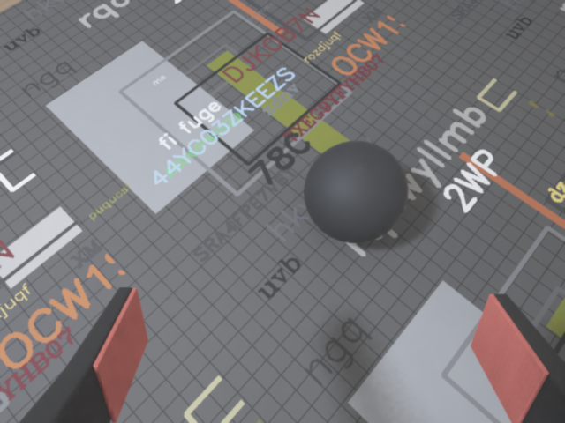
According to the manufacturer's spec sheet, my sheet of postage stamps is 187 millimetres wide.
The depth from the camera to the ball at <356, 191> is 184 millimetres.
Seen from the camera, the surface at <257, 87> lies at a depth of 279 millimetres.
